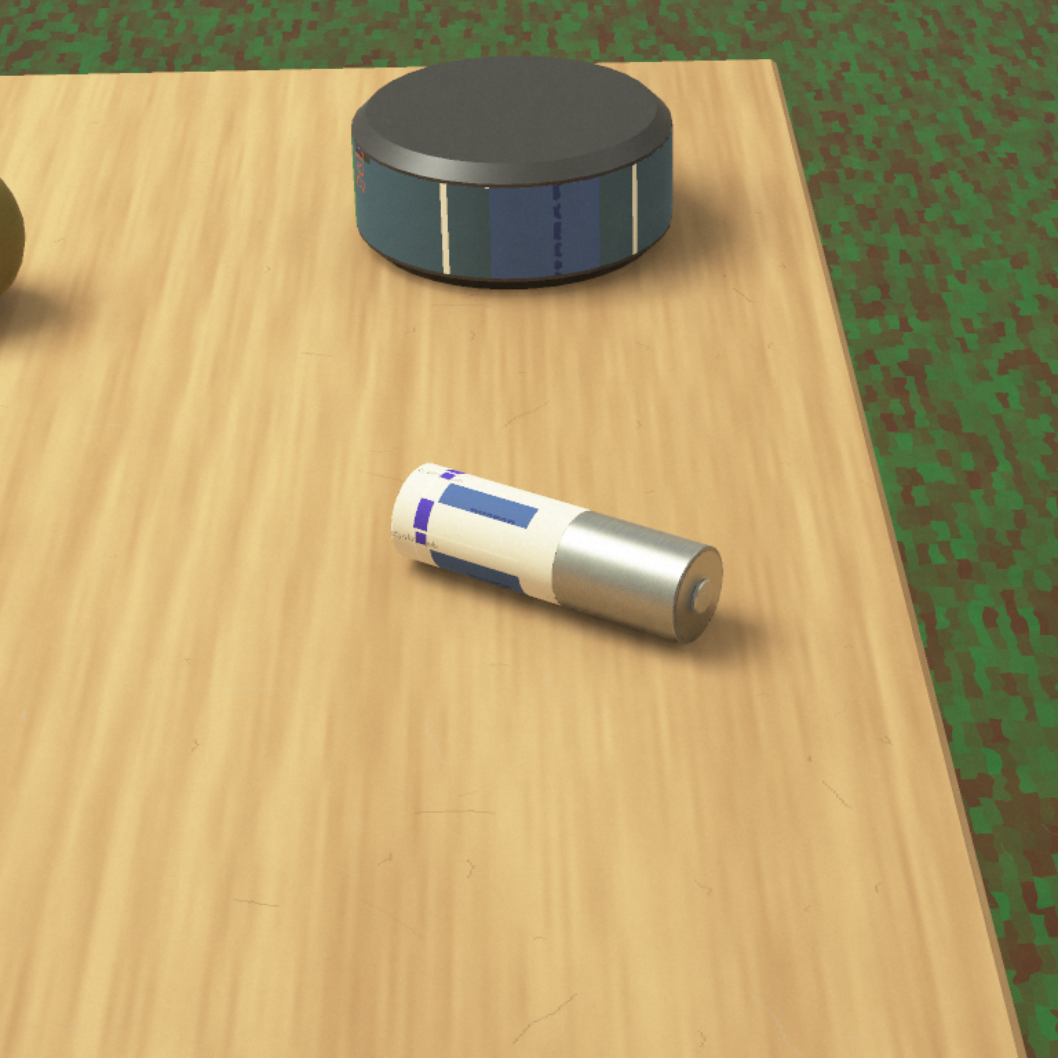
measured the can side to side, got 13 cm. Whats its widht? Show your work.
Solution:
Physical span = 13.0 cm (your figure)
Answer: 13.0 cm
